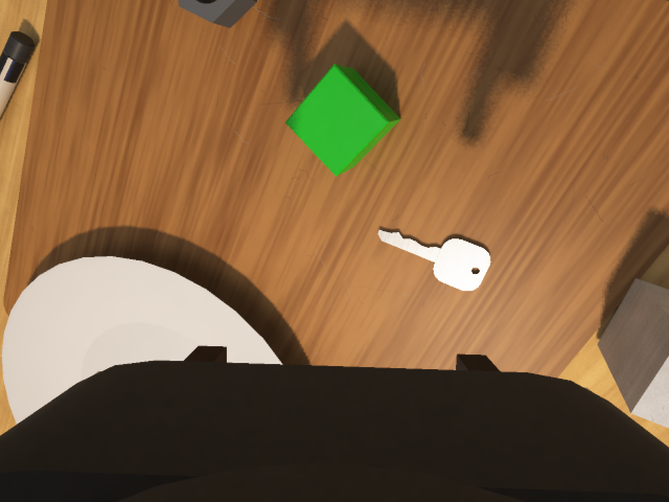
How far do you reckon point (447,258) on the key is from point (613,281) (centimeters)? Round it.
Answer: 7 cm
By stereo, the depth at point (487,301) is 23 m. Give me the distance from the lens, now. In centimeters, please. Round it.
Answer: 23 m can't be right. It looks like about 23 cm.
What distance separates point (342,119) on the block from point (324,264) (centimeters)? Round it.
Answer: 9 cm
